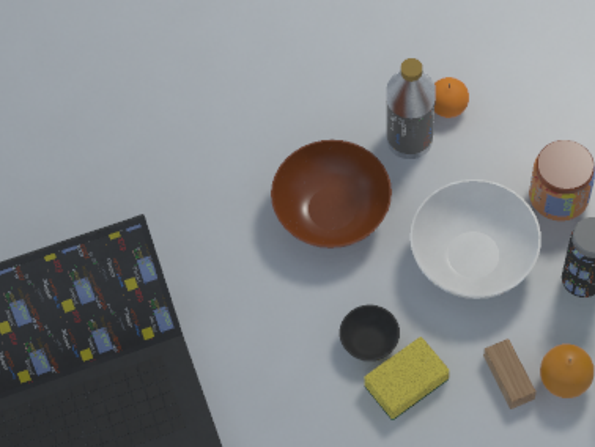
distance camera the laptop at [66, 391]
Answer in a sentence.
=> The range from the camera to the laptop at [66, 391] is 2.23 meters.
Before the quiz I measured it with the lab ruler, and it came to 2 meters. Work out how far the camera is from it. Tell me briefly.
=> The scene depth at the laptop at [66, 391] is 2 meters.
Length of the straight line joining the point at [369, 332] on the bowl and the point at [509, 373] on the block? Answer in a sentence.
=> Between the point at [369, 332] on the bowl and the point at [509, 373] on the block, the distance is 0.18 meters.
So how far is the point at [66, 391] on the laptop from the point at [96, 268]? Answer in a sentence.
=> The straight-line distance between the point at [66, 391] on the laptop and the point at [96, 268] is 0.17 meters.
